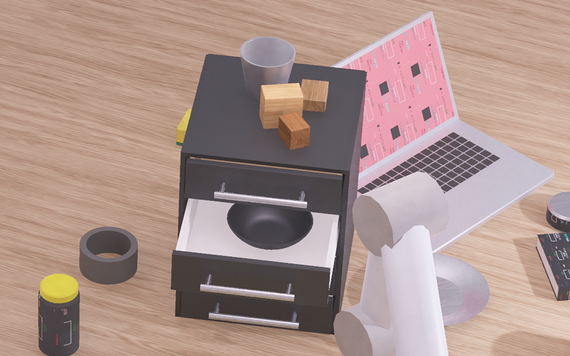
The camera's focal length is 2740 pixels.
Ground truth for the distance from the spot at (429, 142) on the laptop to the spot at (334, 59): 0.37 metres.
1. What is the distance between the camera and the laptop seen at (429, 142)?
5.7 metres
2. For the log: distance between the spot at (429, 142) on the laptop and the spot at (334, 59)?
0.37 metres
